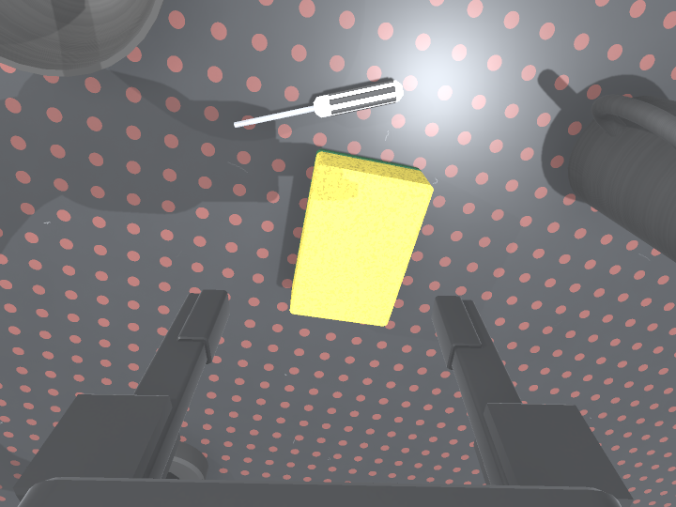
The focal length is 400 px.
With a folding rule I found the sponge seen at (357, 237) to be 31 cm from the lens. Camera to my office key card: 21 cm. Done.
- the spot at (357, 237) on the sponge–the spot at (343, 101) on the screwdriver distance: 10 cm
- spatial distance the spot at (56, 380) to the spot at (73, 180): 24.2 cm
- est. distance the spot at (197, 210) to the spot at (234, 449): 32.7 cm
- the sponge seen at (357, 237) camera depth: 31 cm
